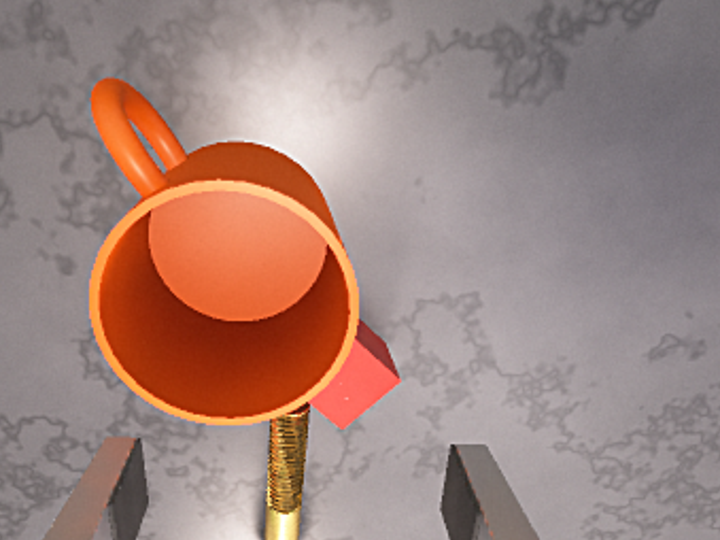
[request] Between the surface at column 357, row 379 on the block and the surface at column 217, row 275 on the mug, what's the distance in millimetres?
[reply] 80 millimetres
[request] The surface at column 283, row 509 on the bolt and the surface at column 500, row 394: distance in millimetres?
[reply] 131 millimetres
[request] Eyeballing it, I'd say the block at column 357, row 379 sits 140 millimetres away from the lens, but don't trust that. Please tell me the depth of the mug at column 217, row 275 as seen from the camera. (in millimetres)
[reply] 251 millimetres
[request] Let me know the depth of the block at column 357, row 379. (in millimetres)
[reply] 244 millimetres
